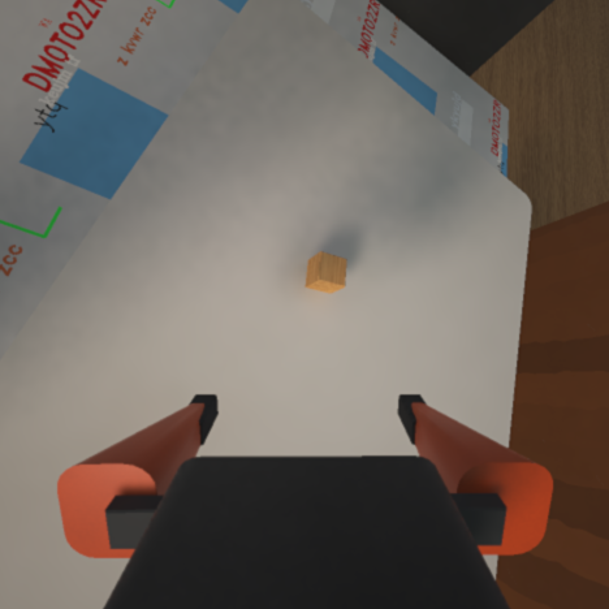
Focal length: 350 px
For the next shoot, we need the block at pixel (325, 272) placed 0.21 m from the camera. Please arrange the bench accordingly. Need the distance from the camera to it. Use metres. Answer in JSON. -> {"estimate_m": 0.251}
